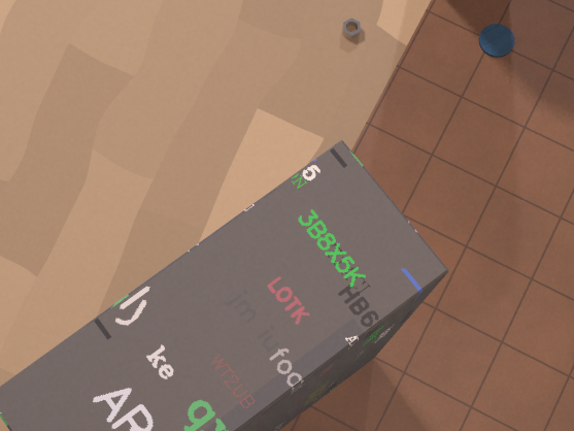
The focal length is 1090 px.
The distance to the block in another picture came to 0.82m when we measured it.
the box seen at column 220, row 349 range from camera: 0.364m
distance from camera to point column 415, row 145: 0.609m
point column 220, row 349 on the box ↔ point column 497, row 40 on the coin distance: 0.331m
